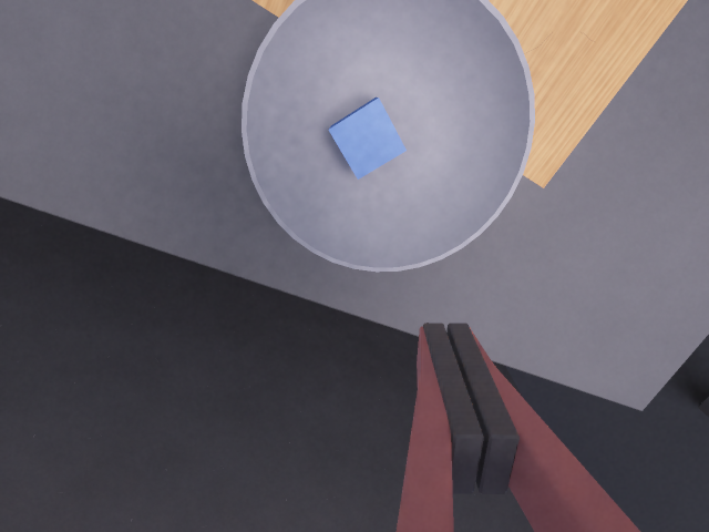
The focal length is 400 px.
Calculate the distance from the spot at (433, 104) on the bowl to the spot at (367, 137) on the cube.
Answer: 2.4 in.
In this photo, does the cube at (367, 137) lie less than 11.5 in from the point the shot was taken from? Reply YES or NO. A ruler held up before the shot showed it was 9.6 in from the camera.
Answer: YES.
